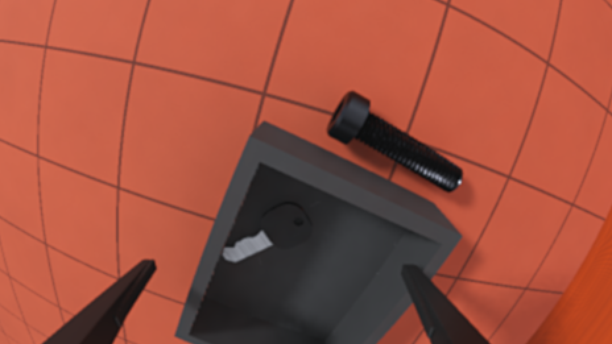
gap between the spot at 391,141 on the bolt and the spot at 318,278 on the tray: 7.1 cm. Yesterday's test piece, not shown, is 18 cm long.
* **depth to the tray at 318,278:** 13.5 cm
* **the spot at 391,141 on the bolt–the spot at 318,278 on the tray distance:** 7.1 cm
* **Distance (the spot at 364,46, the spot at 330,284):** 10.3 cm
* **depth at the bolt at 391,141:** 10.4 cm
